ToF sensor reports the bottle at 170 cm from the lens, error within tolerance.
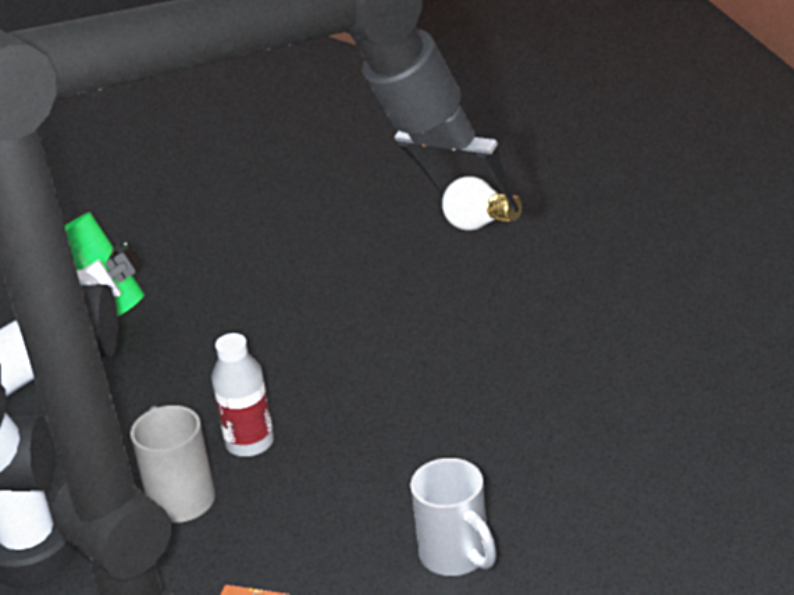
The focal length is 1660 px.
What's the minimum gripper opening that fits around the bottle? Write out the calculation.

Distance from the camera ~ 170.0 cm (given)
Edge pixels: (216, 399), (265, 389)
Apparent size = sqrt((265 - 216)**2 + (399 - 389)**2) = 50 px
Real size = distance from the camera * apparent size / focal length = 170.0 * 50 / 1660 = 5.1 cm
